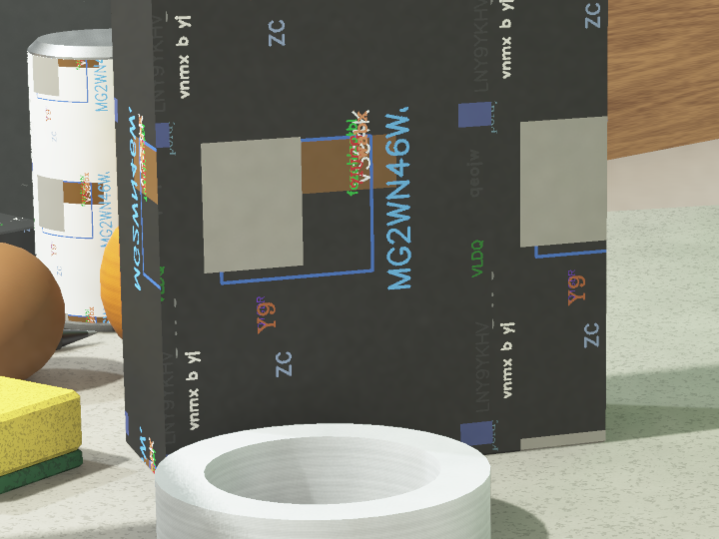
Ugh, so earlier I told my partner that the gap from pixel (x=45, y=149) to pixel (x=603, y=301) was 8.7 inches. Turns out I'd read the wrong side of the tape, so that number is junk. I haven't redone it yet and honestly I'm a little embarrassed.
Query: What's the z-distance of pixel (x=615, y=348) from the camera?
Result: about 43.9 inches
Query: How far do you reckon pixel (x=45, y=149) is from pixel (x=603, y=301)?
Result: about 11.4 inches
